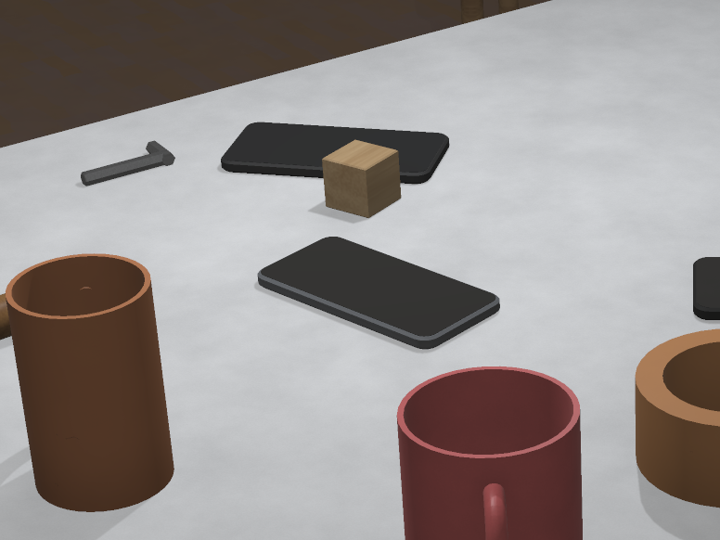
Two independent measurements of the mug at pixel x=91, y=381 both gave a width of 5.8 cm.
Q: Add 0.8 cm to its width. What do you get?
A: 6.6 cm
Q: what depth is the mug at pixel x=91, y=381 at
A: 96 cm
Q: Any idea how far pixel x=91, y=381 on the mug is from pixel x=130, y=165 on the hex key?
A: 35.2 cm
